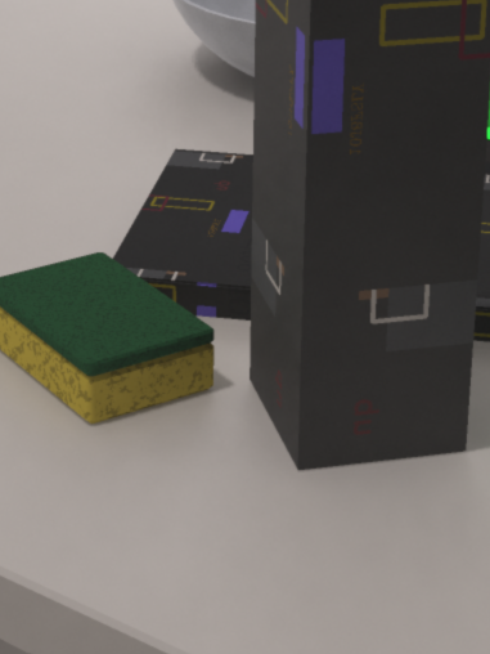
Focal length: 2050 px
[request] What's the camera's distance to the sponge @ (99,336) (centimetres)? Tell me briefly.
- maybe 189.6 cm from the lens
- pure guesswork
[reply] Looks like 77.9 cm.
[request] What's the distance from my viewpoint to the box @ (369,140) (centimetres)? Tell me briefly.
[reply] Roughly 69.2 cm from the viewpoint.
